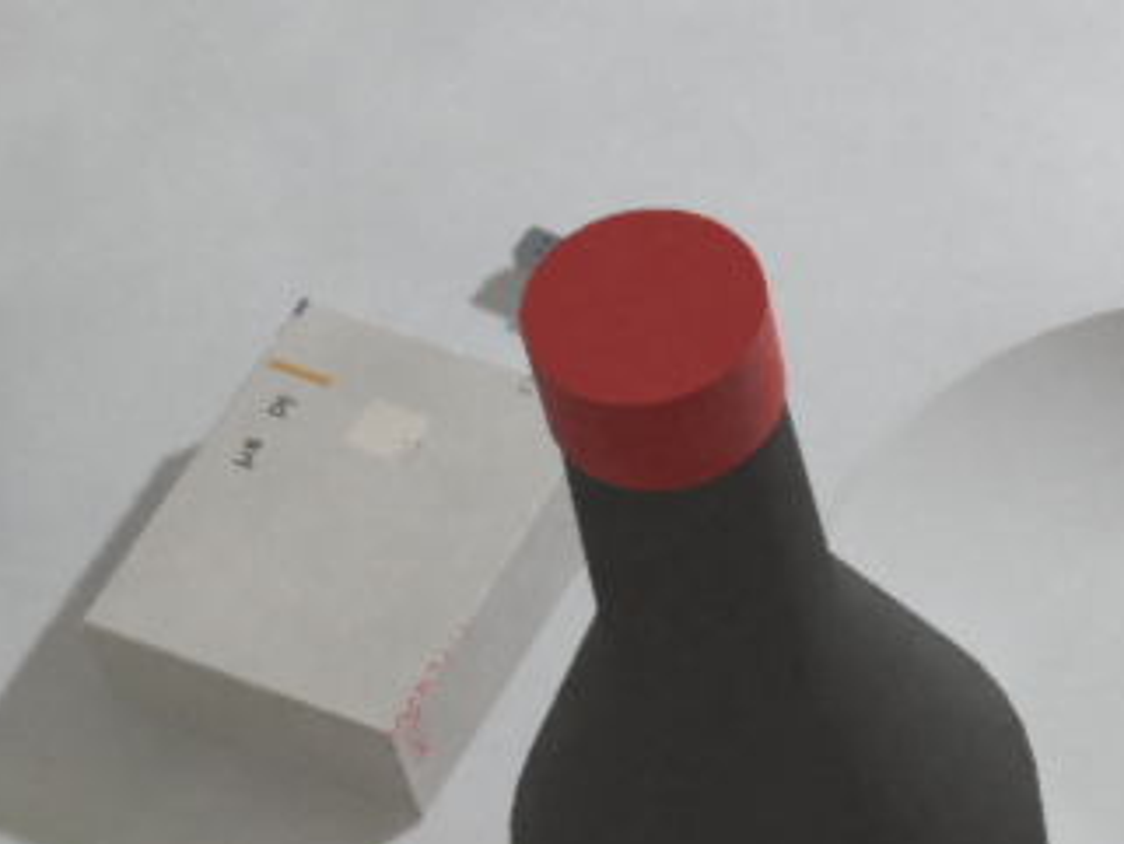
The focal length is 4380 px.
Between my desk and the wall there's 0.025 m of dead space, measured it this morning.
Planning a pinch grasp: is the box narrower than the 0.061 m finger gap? no
